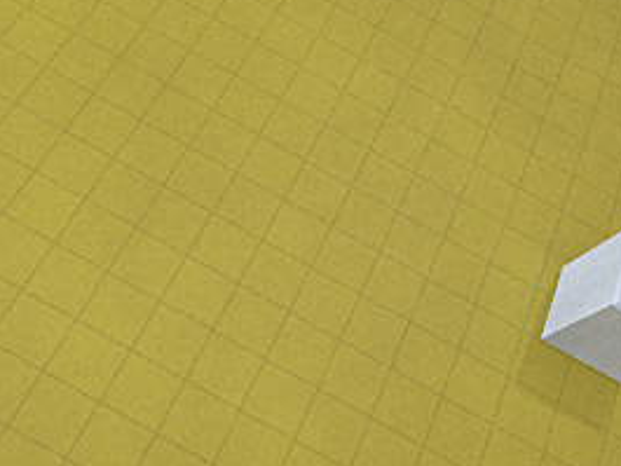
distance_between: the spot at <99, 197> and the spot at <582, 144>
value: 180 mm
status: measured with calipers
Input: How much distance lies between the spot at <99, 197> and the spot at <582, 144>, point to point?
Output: 180 mm.
